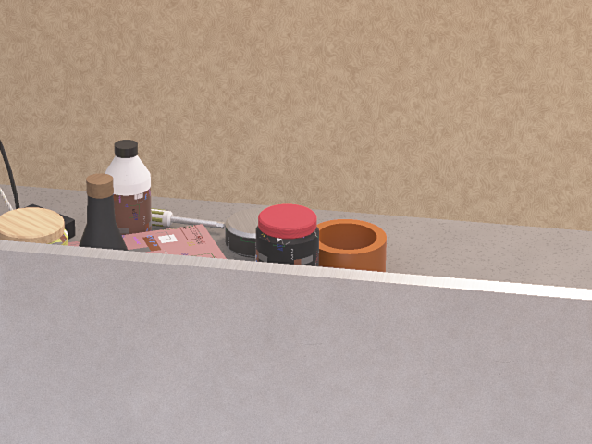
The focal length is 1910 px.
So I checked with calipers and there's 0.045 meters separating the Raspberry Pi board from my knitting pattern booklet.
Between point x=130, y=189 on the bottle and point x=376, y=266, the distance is 0.3 meters.
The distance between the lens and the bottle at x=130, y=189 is 2.4 meters.
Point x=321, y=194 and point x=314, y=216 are 0.6 meters apart.
